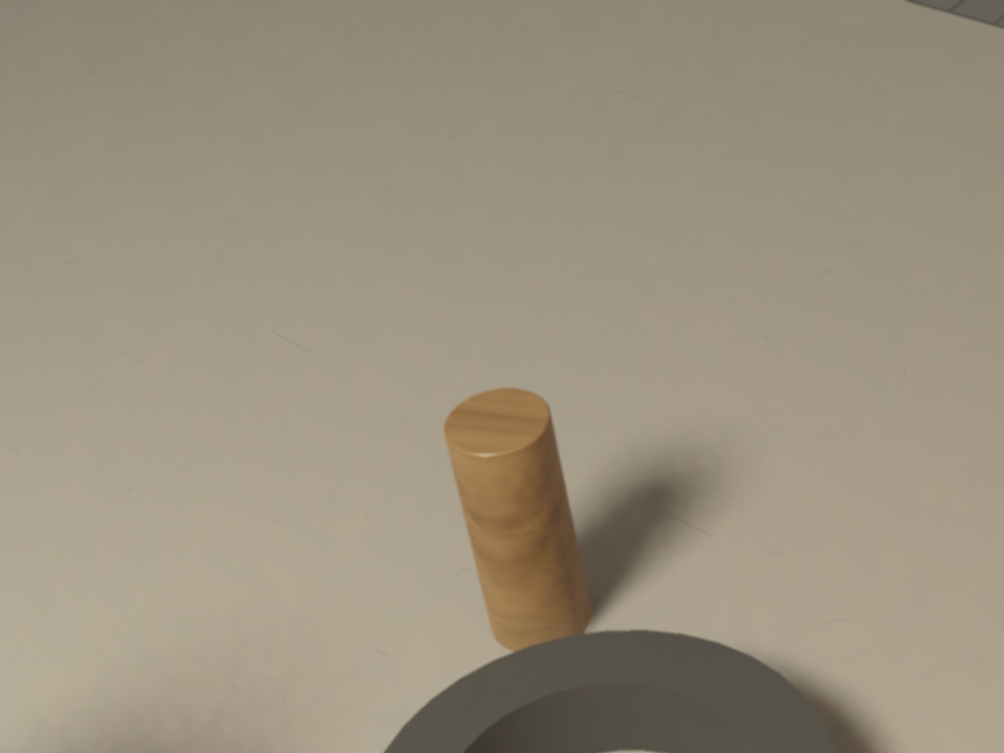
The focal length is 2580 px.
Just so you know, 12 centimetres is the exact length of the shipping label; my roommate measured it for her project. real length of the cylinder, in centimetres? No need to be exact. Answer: 7 centimetres.
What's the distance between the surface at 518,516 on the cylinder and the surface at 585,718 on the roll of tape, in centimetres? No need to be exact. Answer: 5 centimetres.
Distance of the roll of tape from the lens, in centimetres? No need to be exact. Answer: 65 centimetres.
